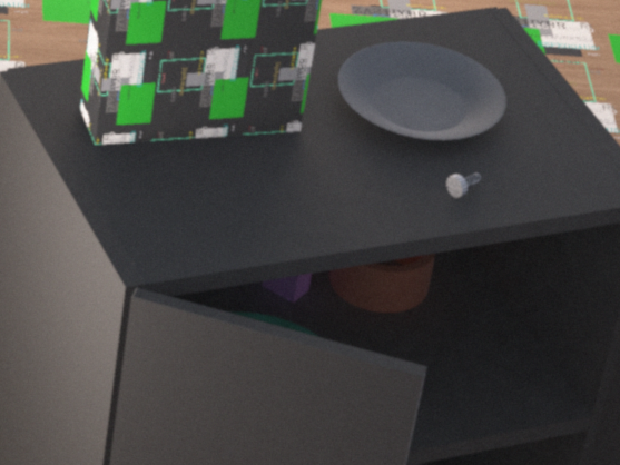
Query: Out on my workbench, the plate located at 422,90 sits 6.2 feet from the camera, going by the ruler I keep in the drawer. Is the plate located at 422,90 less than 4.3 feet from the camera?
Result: nope
